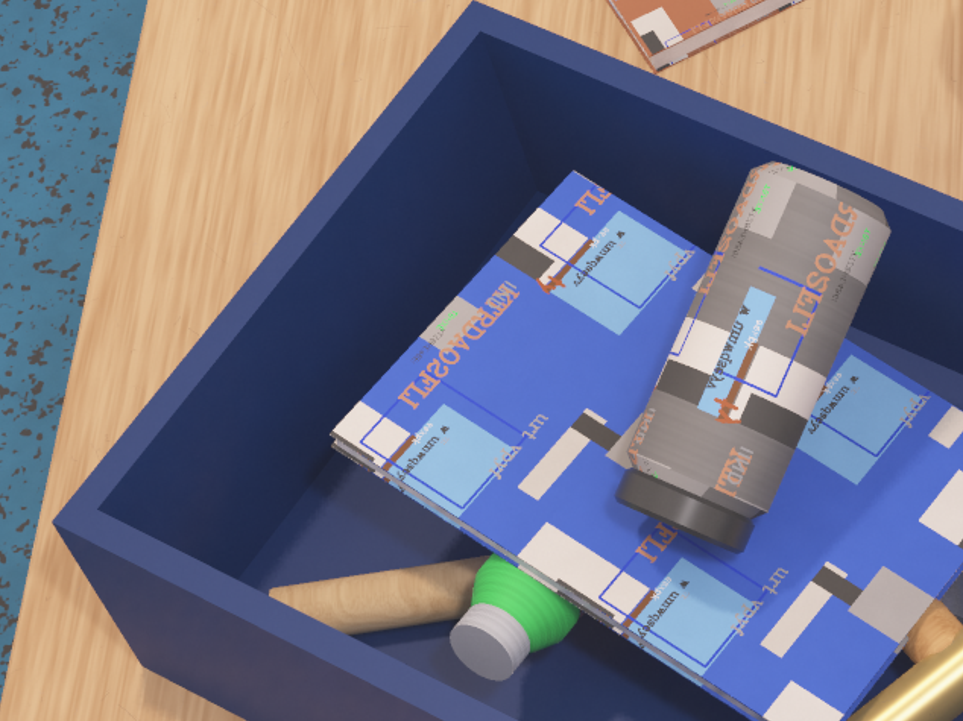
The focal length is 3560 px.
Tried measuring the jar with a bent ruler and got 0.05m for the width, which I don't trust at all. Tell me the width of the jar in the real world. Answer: 0.06m
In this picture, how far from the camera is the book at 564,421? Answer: 1.46m
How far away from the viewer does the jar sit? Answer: 1.39m
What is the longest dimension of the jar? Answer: 0.15m
